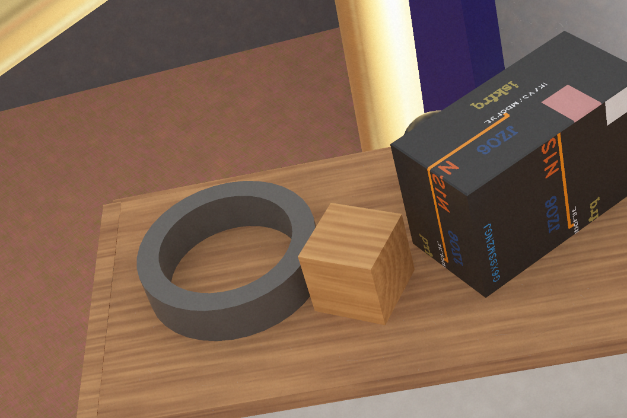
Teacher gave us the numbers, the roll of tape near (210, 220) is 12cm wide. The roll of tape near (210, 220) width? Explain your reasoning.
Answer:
Real size ≈ 12.0 cm (from the question)
There's nothing to calculate: the width is 12.0 cm.
